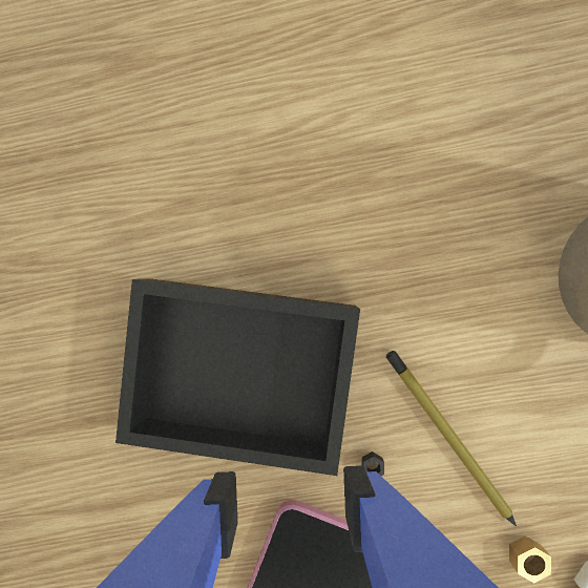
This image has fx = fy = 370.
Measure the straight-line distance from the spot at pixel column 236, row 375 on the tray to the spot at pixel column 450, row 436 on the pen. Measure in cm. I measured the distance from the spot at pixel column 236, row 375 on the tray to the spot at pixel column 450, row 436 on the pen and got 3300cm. I think there's been a mix-up: it looks like 13.5cm, not 3300cm.
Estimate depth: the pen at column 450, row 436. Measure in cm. 22.4cm
